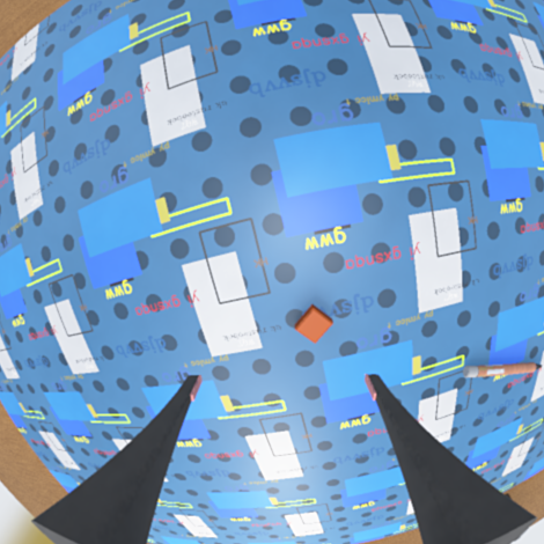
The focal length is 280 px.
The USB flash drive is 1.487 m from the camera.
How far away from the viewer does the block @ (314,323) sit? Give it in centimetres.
19.3cm.
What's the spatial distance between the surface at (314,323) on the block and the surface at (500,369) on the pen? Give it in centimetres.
19.6cm.
